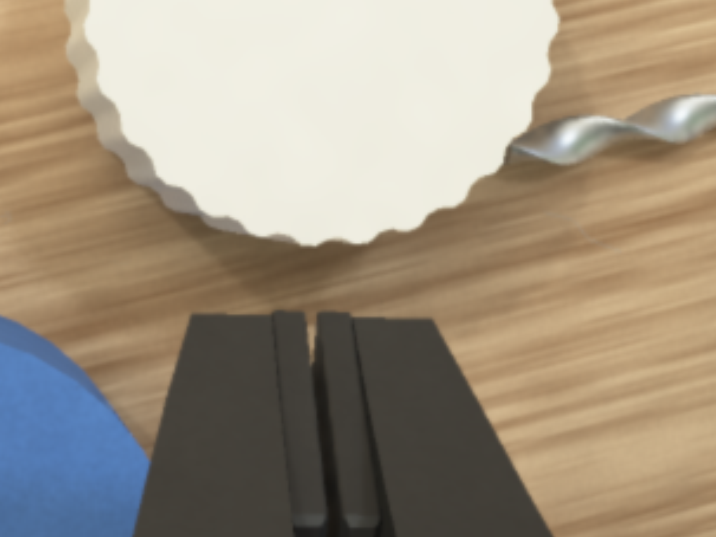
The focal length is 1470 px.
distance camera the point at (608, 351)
185 mm.
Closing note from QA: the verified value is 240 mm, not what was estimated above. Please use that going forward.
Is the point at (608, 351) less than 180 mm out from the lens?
Nope.
